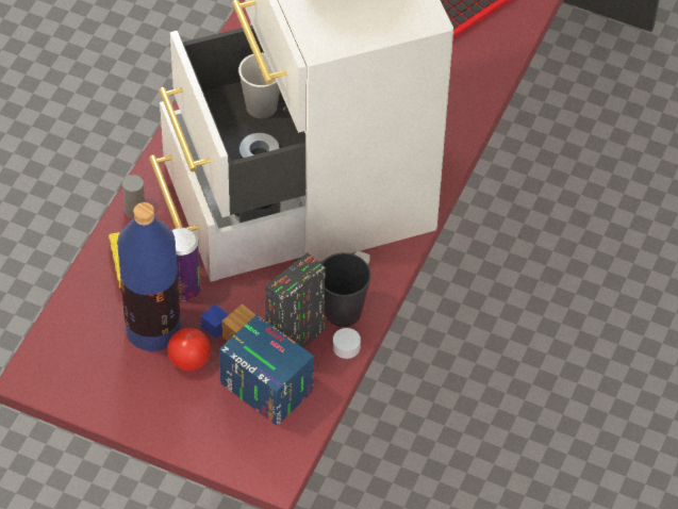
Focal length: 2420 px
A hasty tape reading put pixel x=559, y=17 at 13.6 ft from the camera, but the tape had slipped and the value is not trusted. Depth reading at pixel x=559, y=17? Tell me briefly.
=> Pixel x=559, y=17 sits about 17.7 ft away.
